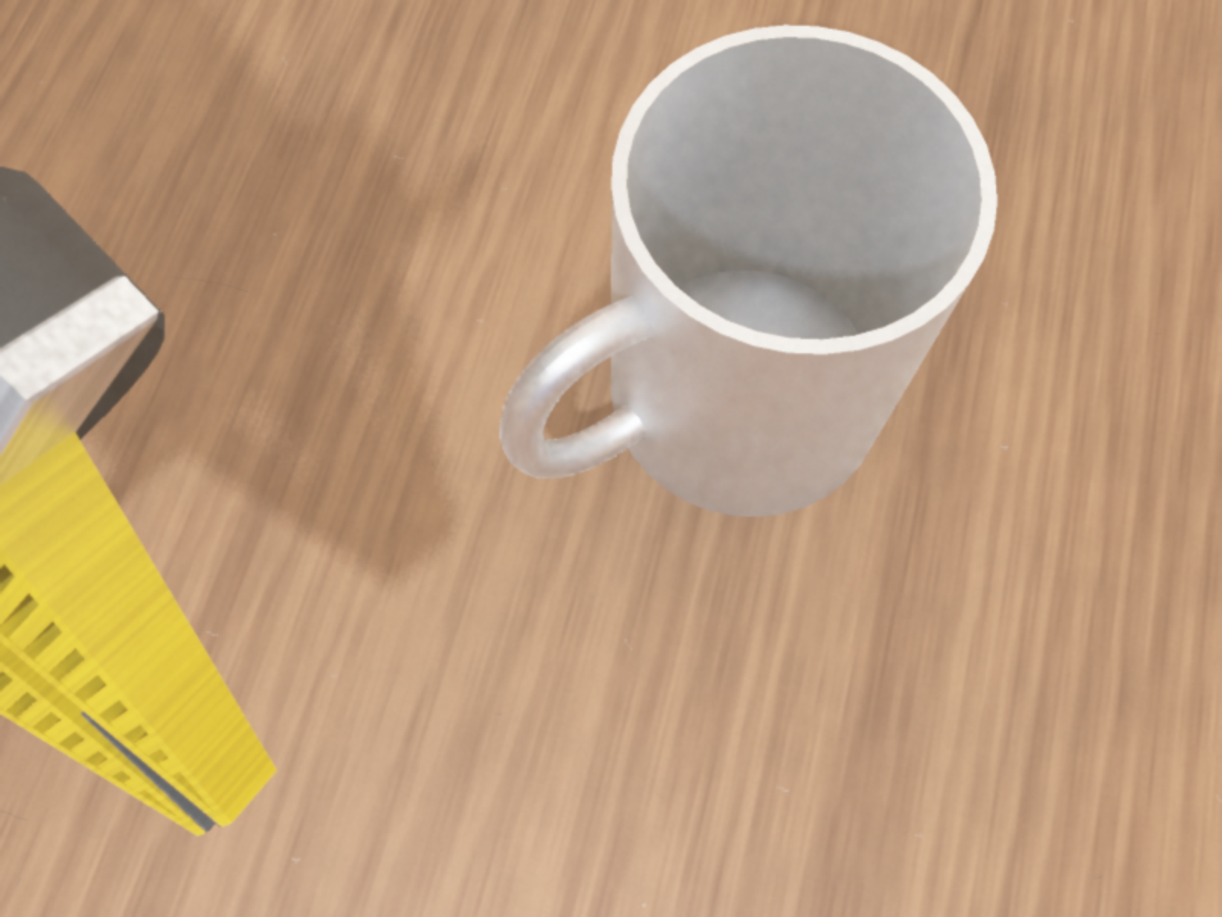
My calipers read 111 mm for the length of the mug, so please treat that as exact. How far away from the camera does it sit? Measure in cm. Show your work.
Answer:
Actual size = 11.1 cm (from the question)
Opposite edges: (674, 494), (868, 38)
Size in the image = √((868 − 674)² + (494 − 38)²) = 496 px
Focal length ≈ 1150 px
Depth = focal length × actual size ÷ size in the image = 1150 × 11.1 ÷ 496 = 25.7 cm
